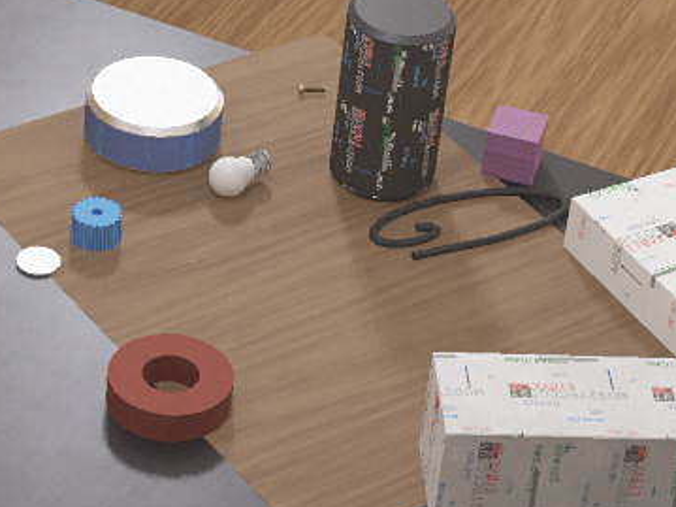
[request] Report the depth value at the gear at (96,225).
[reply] Somewhere near 1.68 m.
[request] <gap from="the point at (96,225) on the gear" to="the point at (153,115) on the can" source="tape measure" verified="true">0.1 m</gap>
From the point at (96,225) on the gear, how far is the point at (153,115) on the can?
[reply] From what you told me, 0.1 m.
